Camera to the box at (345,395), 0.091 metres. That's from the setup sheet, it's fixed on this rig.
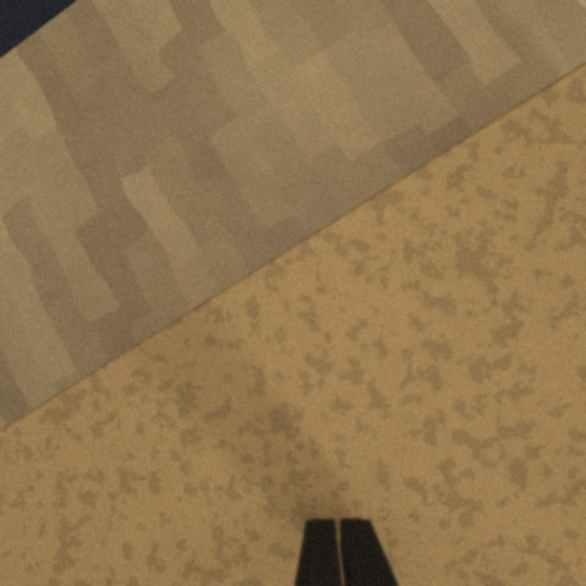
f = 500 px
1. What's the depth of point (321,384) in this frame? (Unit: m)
Depth: 0.092 metres.
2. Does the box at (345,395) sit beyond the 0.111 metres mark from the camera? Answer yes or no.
No.
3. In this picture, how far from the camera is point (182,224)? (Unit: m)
Depth: 0.167 metres.
